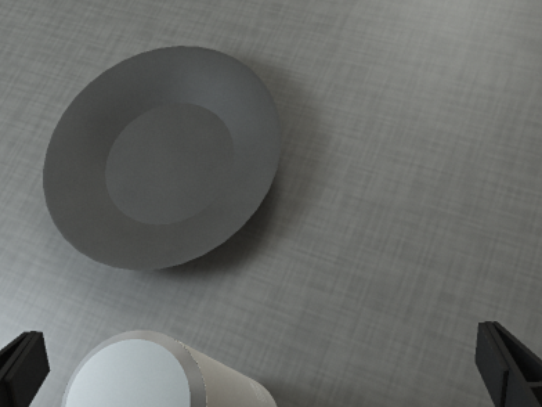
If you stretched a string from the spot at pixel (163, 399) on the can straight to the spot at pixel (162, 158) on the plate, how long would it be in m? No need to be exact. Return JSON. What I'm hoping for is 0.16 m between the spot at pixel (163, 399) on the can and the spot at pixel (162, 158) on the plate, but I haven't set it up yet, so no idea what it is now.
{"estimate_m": 0.22}

